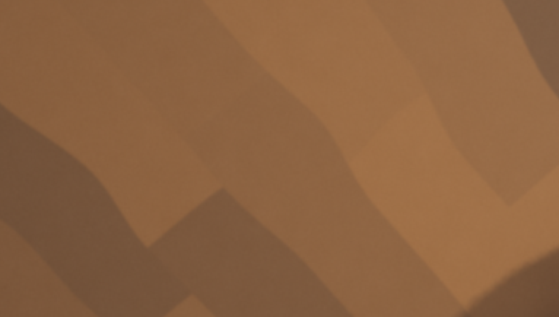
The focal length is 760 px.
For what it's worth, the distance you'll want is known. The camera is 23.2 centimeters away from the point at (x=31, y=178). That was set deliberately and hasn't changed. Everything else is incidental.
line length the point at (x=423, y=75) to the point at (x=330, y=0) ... 3.3 centimeters
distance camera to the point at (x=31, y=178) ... 23.2 centimeters
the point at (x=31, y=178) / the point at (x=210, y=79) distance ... 6.3 centimeters
